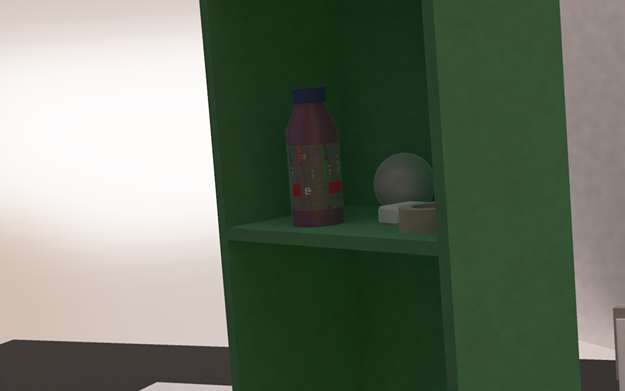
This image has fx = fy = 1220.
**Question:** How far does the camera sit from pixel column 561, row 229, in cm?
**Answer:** 103

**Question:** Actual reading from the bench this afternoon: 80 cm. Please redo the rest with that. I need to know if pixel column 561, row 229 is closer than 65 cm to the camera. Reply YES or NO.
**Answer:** NO.

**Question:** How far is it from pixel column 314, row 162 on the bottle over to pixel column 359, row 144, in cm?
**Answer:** 11

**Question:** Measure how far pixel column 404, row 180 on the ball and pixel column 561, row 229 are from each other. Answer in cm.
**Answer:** 11

